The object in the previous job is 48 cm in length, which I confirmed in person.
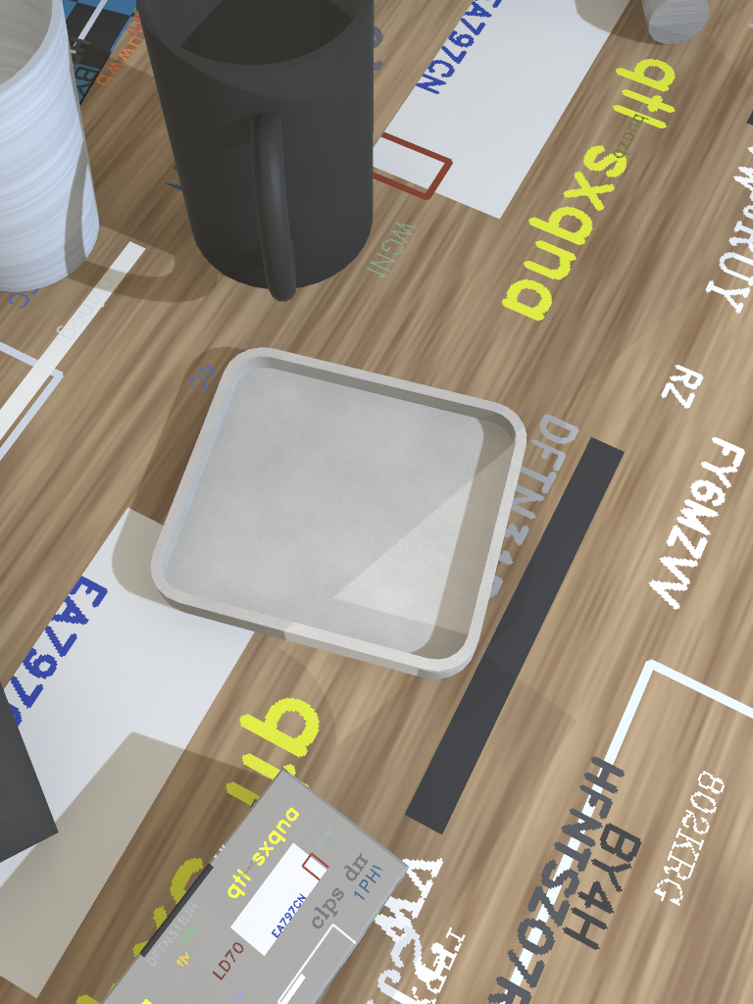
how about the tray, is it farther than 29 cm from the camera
Yes
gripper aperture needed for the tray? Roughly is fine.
12 cm
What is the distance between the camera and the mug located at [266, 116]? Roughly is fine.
Depth: 33 cm.
